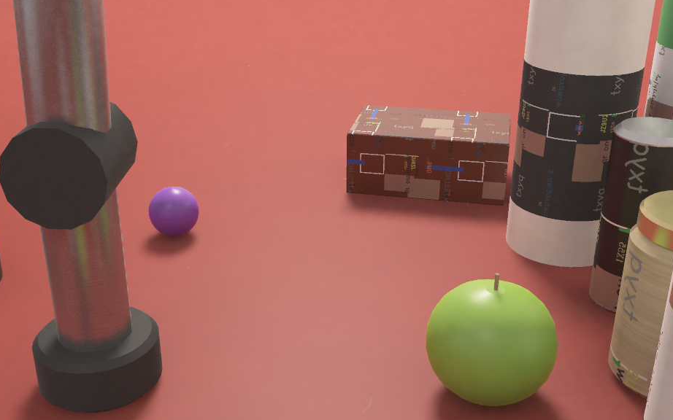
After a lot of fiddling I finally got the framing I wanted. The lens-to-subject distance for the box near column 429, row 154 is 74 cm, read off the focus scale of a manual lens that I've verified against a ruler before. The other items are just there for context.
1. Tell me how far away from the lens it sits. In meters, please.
0.74 m
